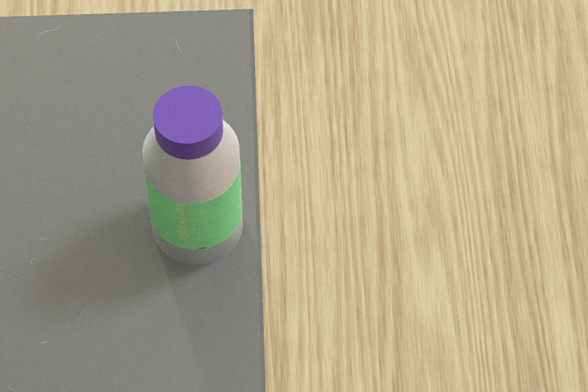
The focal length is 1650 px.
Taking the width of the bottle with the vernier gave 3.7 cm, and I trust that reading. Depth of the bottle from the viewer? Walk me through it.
True size = 3.7 cm, as given
Opposite edges: (145, 177), (240, 172)
Size in the image = sqrt((240 - 145)^2 + (177 - 172)^2) = 95 px
Depth = focal length * true size / size in the image = 1650 * 3.7 / 95 = 64.3 cm
